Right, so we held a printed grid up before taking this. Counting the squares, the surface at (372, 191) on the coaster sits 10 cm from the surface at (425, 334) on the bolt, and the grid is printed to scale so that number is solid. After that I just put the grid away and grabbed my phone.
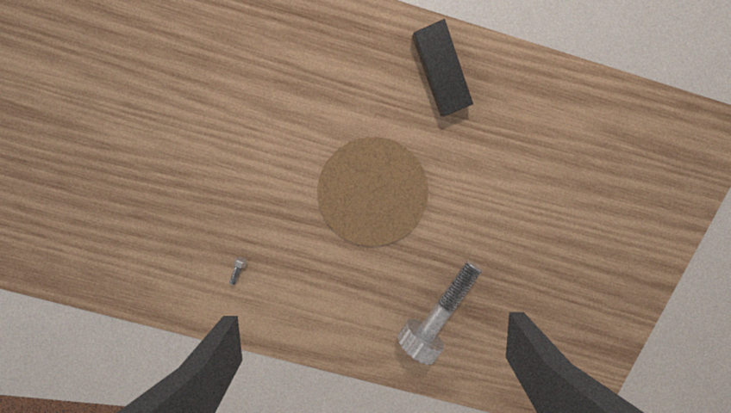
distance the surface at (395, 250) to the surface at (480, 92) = 11 cm.
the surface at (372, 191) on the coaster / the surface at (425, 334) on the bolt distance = 10 cm.
